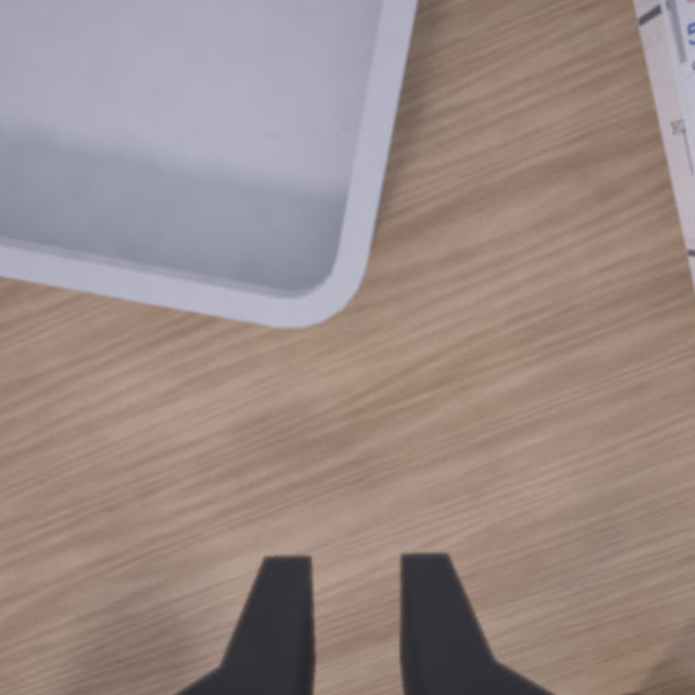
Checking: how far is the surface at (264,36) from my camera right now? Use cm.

~12.5 centimetres

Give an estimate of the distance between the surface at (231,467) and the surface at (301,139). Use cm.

~8.4 centimetres

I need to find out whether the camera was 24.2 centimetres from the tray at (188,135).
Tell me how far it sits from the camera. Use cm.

~13 centimetres

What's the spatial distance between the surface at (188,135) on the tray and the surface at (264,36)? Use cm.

~2.7 centimetres

